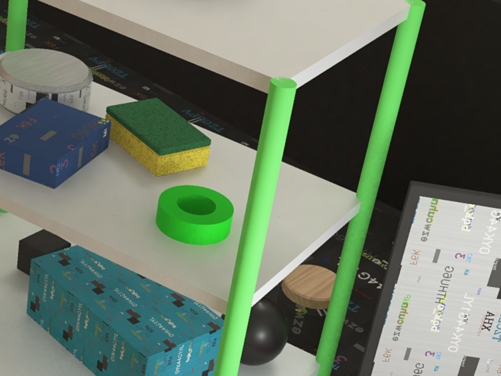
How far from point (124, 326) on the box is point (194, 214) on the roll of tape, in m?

about 0.15 m

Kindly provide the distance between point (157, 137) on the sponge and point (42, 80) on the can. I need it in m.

about 0.122 m

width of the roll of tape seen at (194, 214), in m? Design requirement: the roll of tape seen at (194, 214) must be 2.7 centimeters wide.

about 0.059 m

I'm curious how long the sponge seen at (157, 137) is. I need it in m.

about 0.093 m

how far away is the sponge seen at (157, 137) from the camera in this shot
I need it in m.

about 1.06 m

